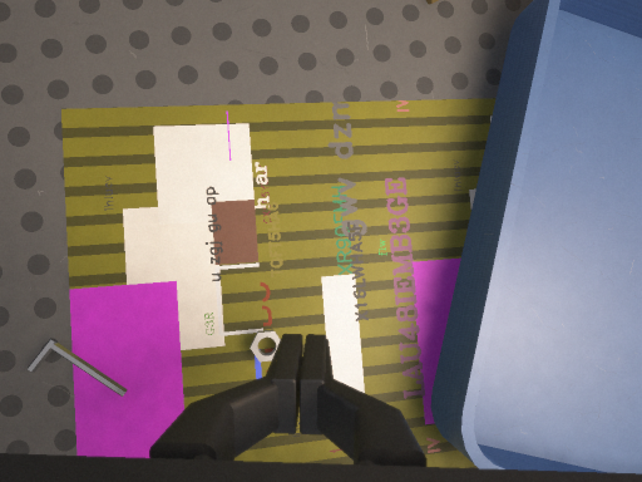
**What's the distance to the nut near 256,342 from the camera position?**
roughly 7.9 inches

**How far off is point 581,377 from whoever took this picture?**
roughly 8.9 inches

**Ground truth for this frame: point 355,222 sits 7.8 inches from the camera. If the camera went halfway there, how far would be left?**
3.9 inches

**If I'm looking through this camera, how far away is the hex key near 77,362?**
roughly 6.9 inches

